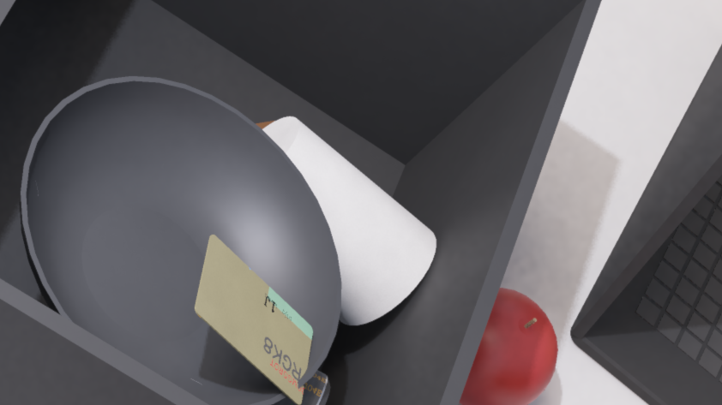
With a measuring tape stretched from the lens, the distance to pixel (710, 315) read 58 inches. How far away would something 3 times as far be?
174 inches

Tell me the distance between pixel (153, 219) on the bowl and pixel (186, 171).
1.4 inches

